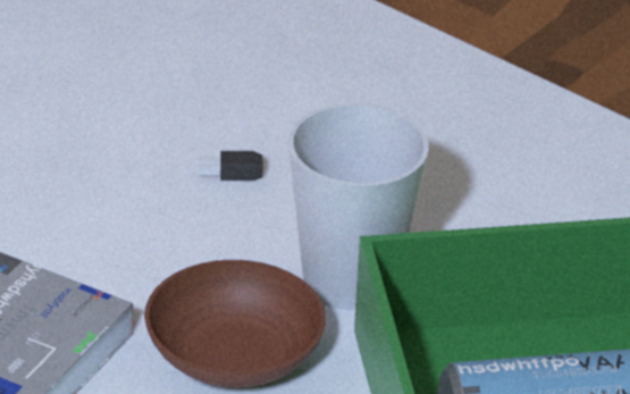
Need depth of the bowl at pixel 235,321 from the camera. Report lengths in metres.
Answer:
~1.91 meters
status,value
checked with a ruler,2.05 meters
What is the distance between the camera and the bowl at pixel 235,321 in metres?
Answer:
2.05 meters
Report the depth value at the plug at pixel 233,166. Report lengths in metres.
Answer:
~2.17 meters
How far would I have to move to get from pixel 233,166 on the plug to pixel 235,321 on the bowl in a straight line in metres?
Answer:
~0.16 meters
